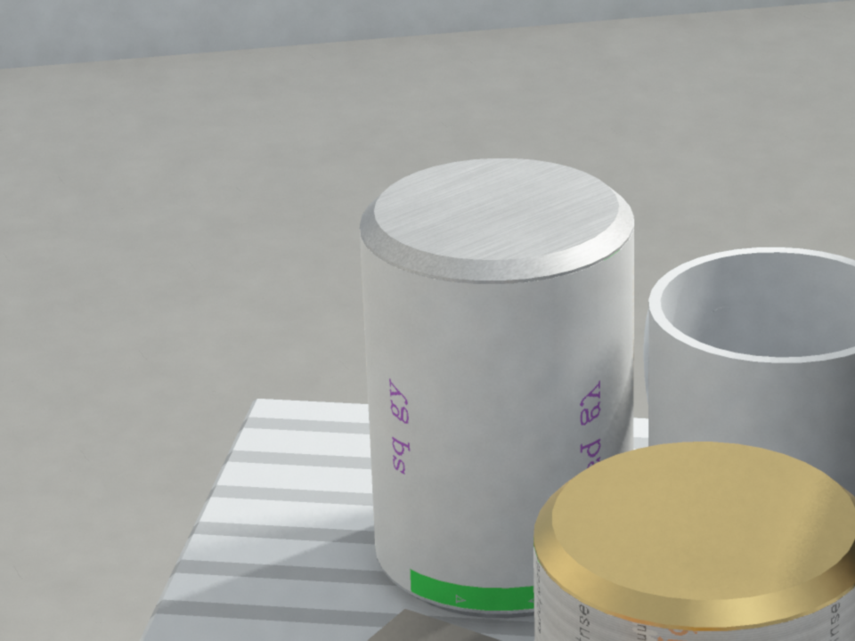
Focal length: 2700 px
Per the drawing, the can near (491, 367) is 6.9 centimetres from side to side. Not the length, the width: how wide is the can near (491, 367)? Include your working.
True size ≈ 6.9 cm (given)
There's nothing to calculate: the width is 6.9 cm.
